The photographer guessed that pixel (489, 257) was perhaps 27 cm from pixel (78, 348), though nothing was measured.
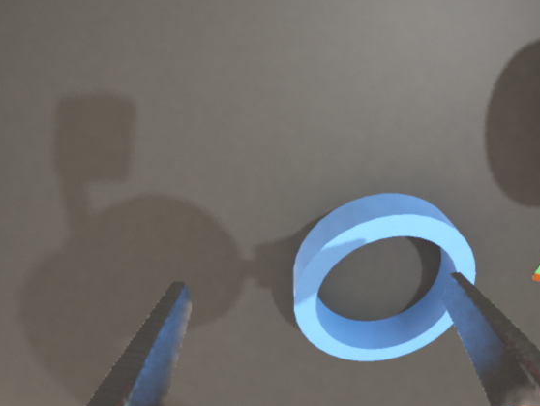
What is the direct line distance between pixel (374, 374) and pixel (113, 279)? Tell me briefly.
Around 19.2 cm.
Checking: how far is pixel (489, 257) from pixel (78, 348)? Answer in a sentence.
I'd say 30.3 cm.
